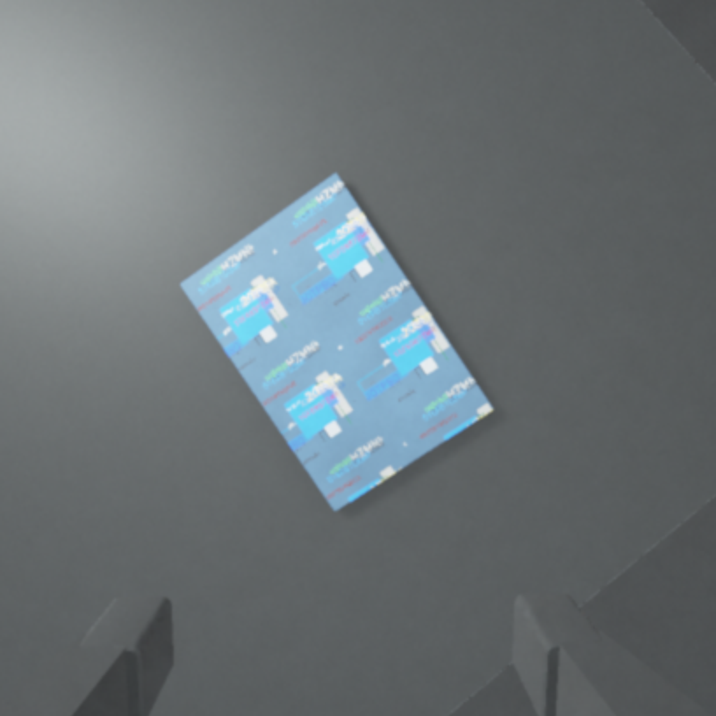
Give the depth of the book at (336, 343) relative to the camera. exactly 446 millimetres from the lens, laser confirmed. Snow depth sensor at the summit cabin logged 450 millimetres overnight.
It's 446 millimetres, as stated.

